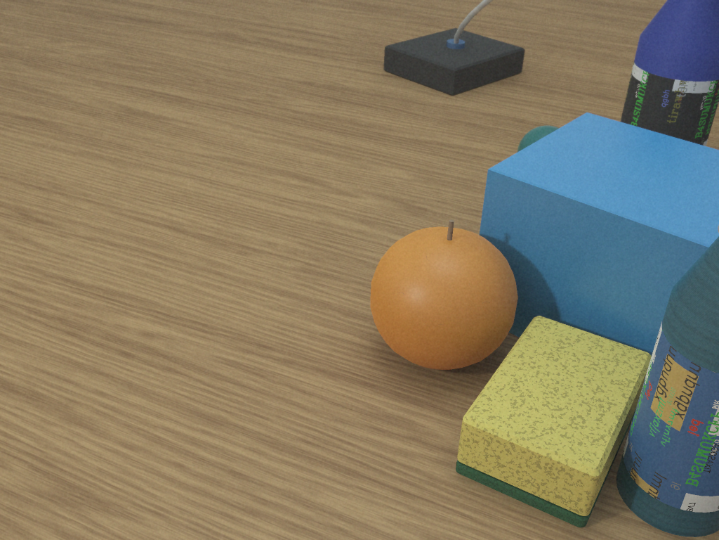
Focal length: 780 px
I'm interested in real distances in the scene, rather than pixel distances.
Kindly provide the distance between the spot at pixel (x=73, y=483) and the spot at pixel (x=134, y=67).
Straight-line distance, the spot at pixel (x=73, y=483) to the spot at pixel (x=134, y=67): 0.552 m.
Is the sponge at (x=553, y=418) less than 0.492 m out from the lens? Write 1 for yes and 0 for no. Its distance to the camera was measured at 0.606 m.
0
